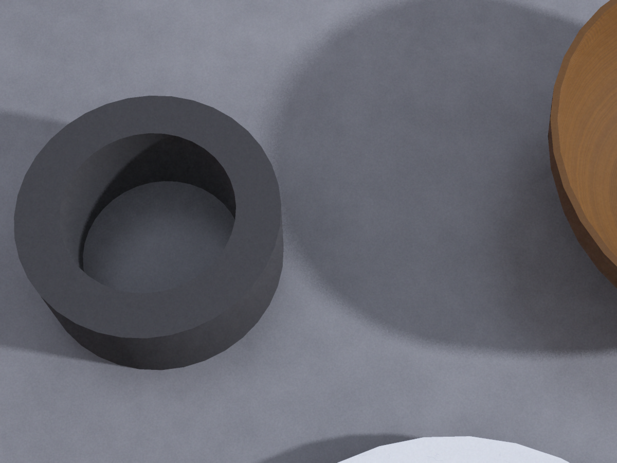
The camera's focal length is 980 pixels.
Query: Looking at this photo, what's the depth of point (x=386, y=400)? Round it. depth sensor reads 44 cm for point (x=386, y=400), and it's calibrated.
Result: 44 cm
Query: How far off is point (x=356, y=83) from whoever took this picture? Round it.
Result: Around 51 cm
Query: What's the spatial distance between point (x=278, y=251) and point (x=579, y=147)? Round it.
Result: Around 15 cm
